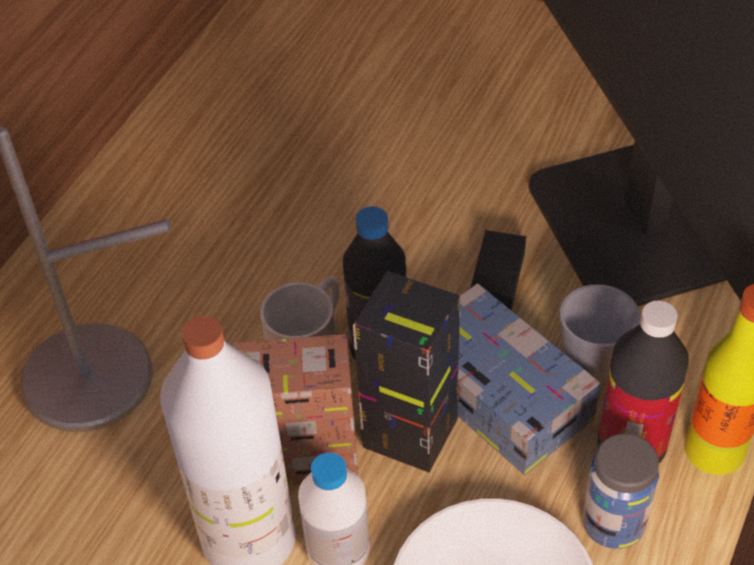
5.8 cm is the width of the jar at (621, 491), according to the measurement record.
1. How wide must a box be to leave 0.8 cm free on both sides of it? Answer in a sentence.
That comes to 7.4 cm.
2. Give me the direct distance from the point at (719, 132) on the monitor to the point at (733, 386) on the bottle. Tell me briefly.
Straight line: 23.1 cm.
